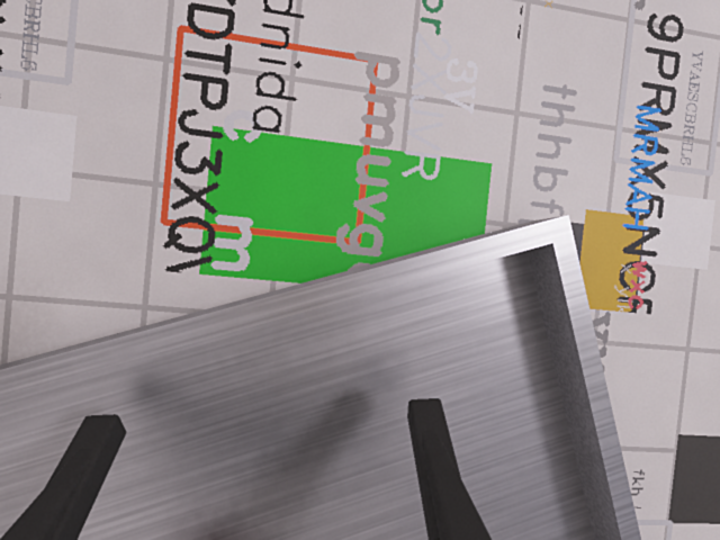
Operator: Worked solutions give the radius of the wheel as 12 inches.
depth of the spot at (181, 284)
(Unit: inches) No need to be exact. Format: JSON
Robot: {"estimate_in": 6}
